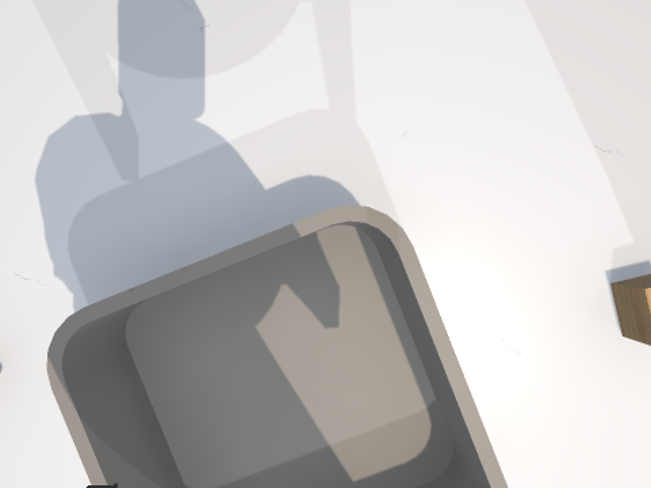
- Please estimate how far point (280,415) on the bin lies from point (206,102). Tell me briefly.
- Looks like 16.2 centimetres.
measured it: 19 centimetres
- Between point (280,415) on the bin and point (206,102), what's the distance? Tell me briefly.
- It comes to 19 centimetres.
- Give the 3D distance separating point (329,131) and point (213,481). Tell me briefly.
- Straight line: 21.9 centimetres.
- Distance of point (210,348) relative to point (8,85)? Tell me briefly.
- 19.7 centimetres
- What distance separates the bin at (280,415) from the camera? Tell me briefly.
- It's 33.2 centimetres away.
